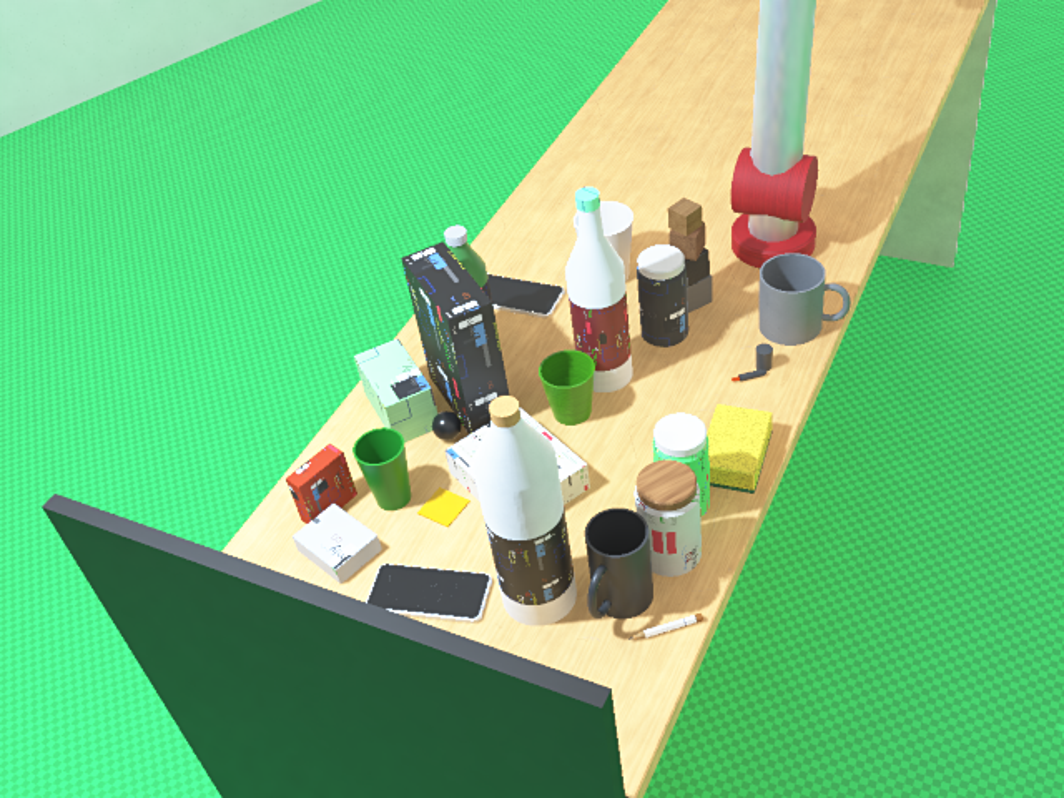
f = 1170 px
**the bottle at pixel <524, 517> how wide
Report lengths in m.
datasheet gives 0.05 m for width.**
0.05 m

